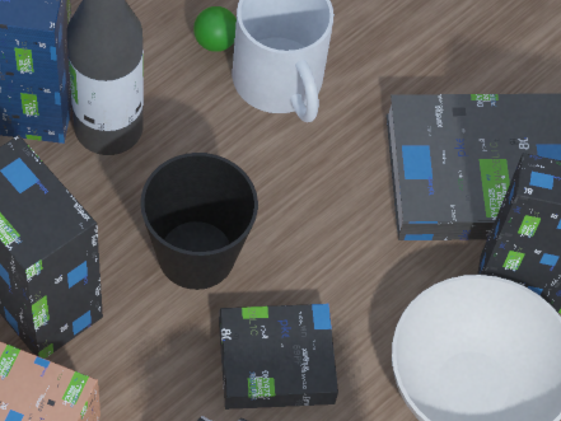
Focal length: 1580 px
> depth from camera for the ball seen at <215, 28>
137 cm.
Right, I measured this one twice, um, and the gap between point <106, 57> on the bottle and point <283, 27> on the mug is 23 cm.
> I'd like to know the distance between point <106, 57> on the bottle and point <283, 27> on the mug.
23 cm.
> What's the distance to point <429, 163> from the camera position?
133.6 cm.
